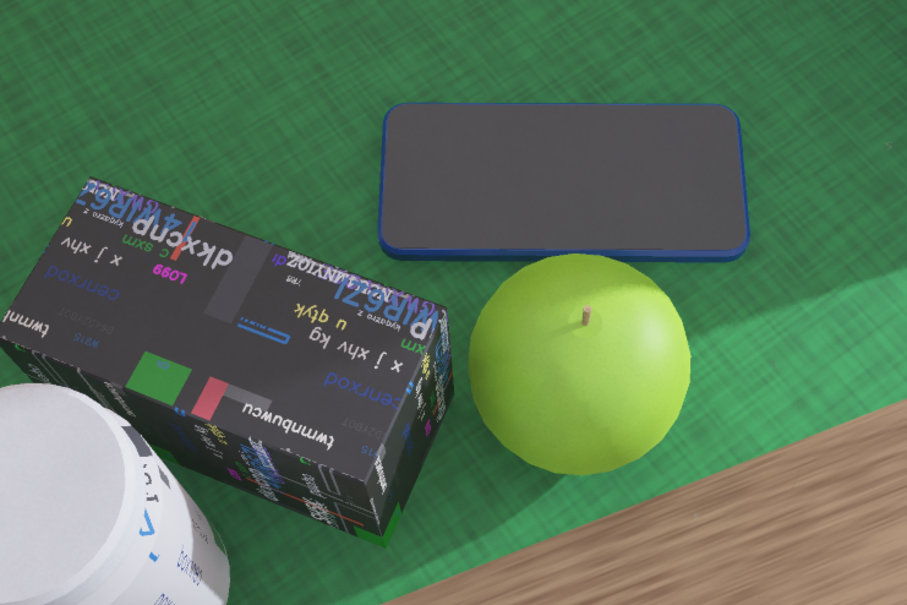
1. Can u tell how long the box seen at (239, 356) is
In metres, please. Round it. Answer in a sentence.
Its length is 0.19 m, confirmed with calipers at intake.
No need to estimate: it's 0.19 m.
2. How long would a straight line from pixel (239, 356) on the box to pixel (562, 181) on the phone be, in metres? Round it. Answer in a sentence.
I get 0.22 m.
